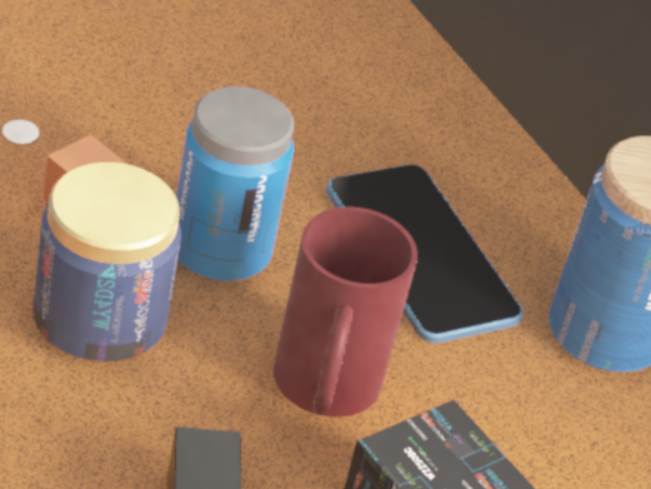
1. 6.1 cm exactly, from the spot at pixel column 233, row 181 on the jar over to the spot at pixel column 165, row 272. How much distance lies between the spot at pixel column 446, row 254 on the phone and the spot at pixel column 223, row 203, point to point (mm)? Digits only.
138
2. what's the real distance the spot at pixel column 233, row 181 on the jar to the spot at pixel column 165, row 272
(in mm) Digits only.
61
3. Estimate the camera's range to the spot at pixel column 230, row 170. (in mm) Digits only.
969
